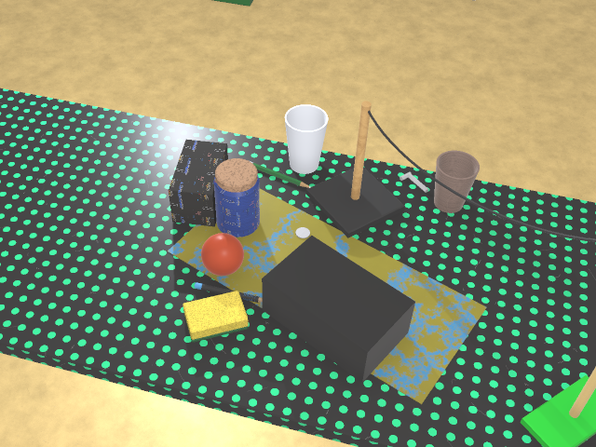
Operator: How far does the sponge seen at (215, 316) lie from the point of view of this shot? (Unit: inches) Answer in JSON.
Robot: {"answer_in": 43}
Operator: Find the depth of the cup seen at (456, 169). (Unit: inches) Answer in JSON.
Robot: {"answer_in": 50.5}
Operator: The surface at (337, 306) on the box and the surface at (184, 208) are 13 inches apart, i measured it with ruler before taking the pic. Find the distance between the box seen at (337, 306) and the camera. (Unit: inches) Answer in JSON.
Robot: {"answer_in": 41.2}
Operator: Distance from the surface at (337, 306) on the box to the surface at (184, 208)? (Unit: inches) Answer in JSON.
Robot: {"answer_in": 13}
